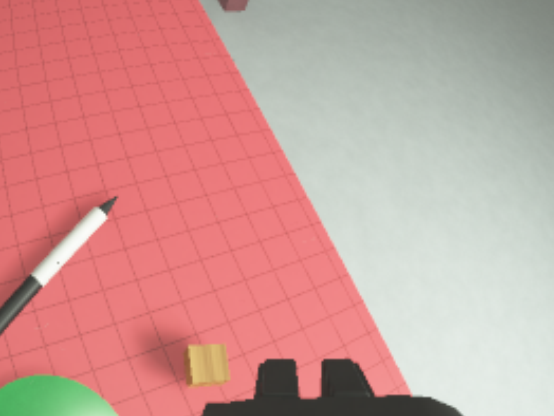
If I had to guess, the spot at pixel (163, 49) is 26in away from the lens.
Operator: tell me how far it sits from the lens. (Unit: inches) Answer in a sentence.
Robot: In camera coordinates, the spot at pixel (163, 49) has a depth of 14.9in.
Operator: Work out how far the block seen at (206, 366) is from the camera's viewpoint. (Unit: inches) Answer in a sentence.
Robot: The range from the camera to the block seen at (206, 366) is 9.5in.
